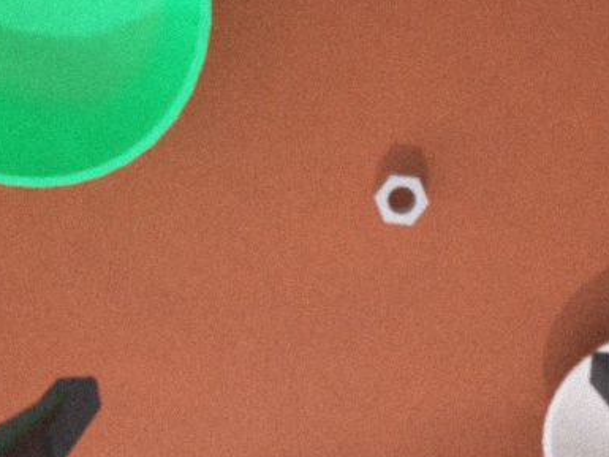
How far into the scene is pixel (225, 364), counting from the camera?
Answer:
29.4 cm
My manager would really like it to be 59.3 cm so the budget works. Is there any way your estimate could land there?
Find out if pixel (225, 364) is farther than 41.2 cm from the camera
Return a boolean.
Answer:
False
